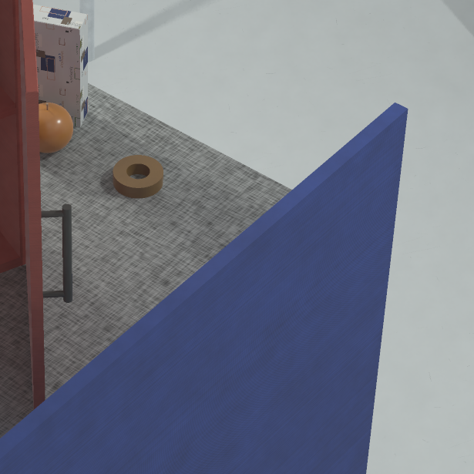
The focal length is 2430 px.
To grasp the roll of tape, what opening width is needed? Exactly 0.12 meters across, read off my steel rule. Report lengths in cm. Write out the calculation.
True size = 12.0 cm (from the question)
There's nothing to calculate: the width is 12.0 cm.
